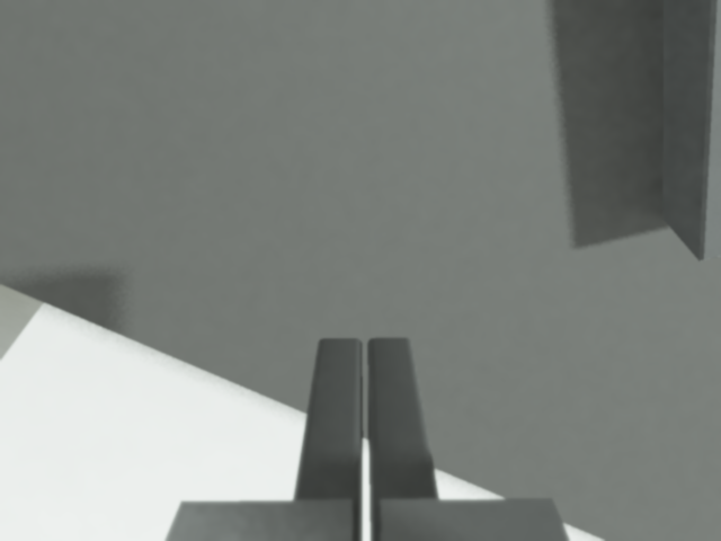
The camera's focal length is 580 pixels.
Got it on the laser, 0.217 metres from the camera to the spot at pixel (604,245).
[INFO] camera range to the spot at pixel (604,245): 0.217 metres.
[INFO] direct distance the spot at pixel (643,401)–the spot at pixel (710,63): 0.166 metres.
